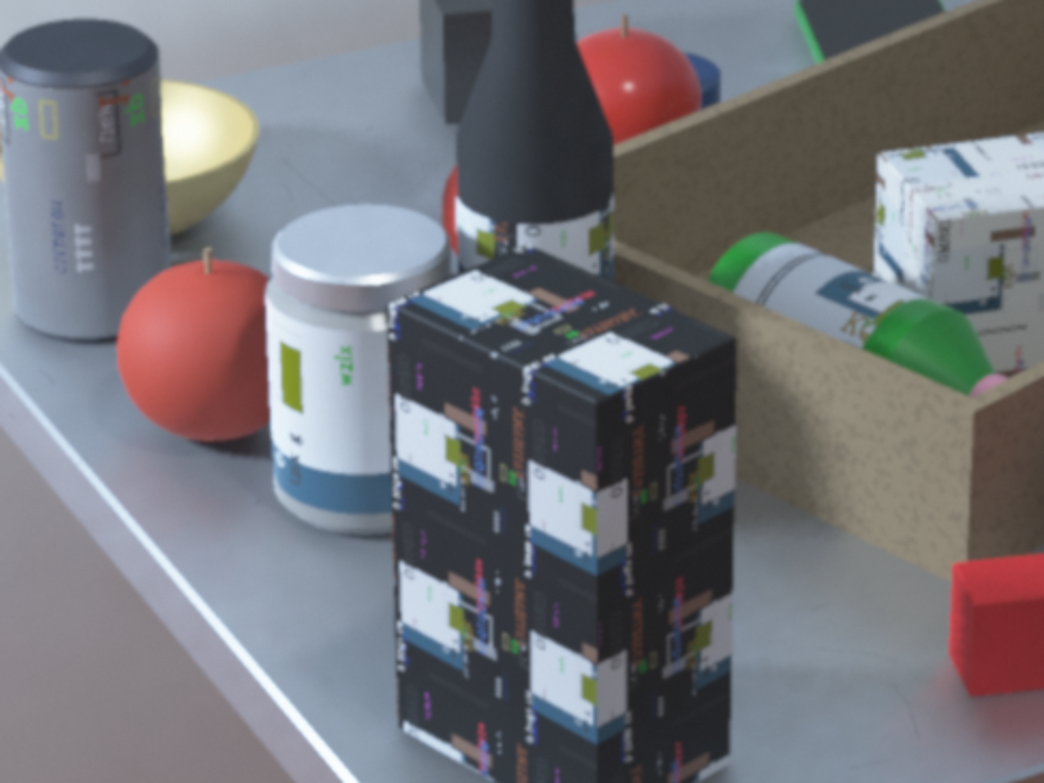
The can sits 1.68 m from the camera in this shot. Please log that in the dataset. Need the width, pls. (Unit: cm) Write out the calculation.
Distance ~ 168.0 cm (as stated)
Edges: (4, 185), (164, 176)
Apparent size = sqrt((164 - 4)**2 + (185 - 176)**2) = 160 px
Focal length ~ 3930 px
Real size = distance * apparent size / focal length = 168.0 * 160 / 3930 = 6.8 cm
